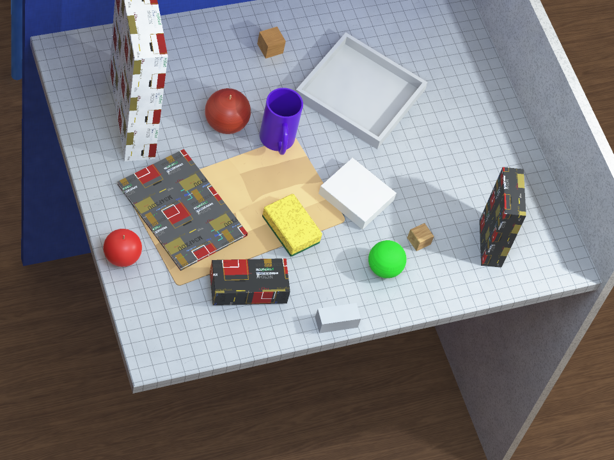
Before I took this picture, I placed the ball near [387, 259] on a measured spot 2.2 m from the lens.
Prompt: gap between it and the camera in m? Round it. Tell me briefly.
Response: You said it's 2.2 m.

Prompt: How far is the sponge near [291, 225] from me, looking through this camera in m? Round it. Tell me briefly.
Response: Depth: 2.2 m.

